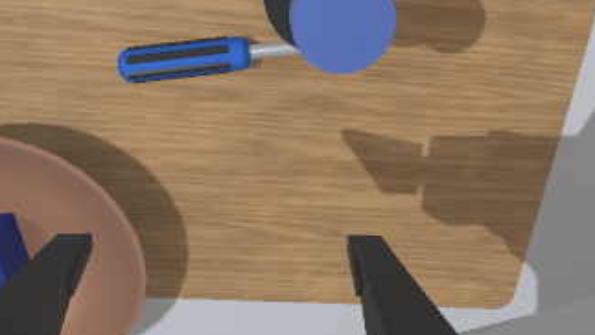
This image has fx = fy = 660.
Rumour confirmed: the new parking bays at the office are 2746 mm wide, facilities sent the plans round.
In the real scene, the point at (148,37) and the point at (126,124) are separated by 49 mm, point to point.
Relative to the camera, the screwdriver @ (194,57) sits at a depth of 313 mm.
